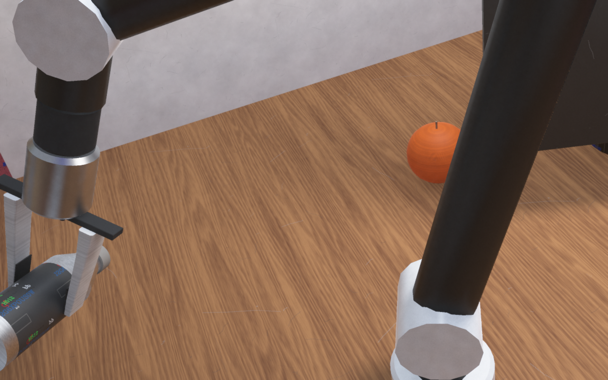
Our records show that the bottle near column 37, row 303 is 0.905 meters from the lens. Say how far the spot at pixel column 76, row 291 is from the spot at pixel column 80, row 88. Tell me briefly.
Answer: Straight line: 0.275 meters.
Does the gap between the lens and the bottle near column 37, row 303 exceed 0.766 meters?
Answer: Yep
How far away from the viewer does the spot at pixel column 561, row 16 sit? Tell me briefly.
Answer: 0.601 meters.
